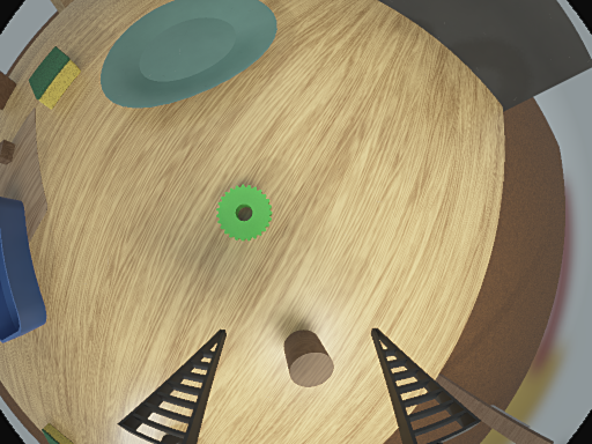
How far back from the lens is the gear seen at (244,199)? 14.2 centimeters
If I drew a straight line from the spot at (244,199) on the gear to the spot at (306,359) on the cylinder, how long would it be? 11.3 centimeters
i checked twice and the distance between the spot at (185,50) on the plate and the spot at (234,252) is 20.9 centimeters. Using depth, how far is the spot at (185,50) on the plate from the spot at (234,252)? 20.9 centimeters
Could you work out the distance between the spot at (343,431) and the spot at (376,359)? 10.6 centimeters
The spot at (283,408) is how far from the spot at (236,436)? 6.9 centimeters
